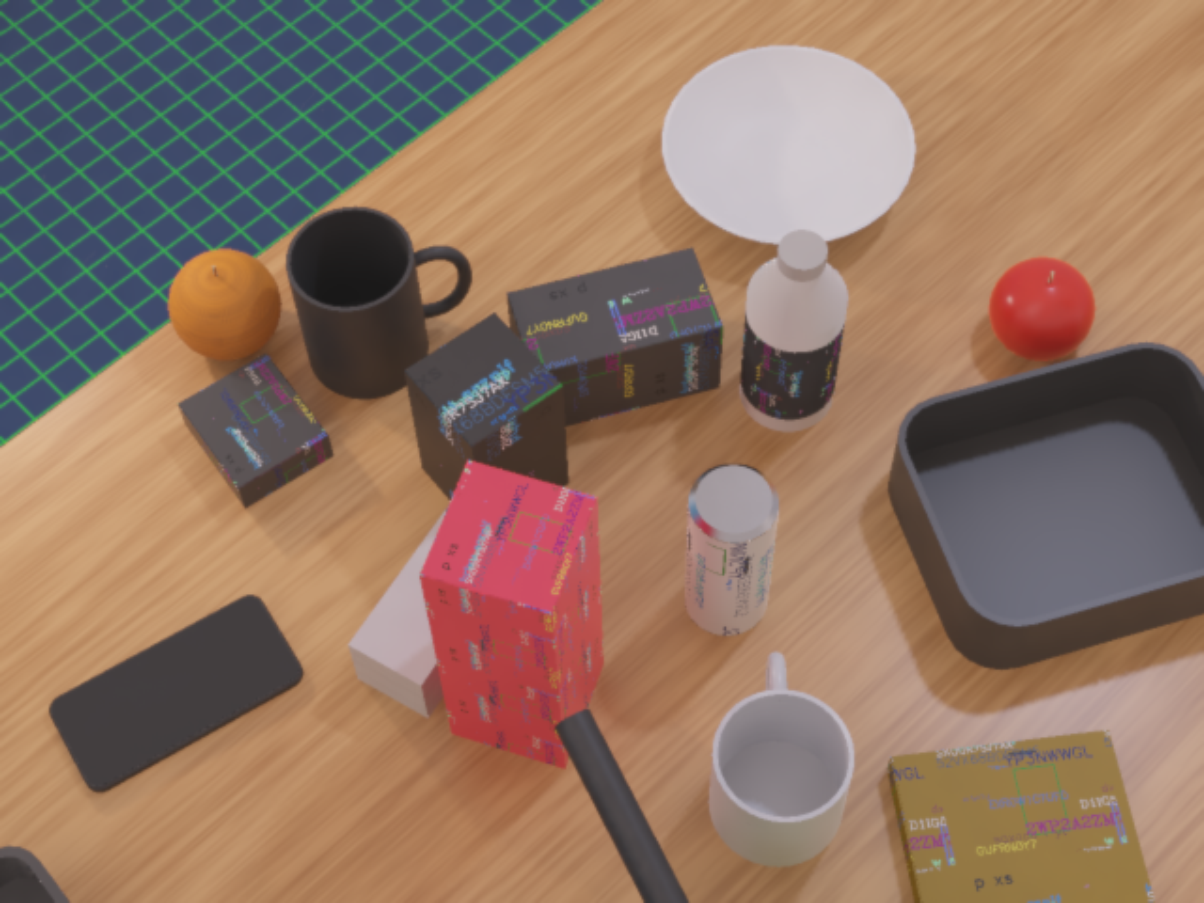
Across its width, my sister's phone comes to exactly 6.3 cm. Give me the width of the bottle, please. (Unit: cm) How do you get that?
Distance ~ 129.5 cm
Endpoints: (746, 325), (841, 335)
Size in pixels = sqrt((841 - 746)**2 + (335 - 325)**2) = 96 px
Focal length ~ 2060 px
Actual size = distance * size in pixels / focal length = 129.5 * 96 / 2060 = 6.0 cm
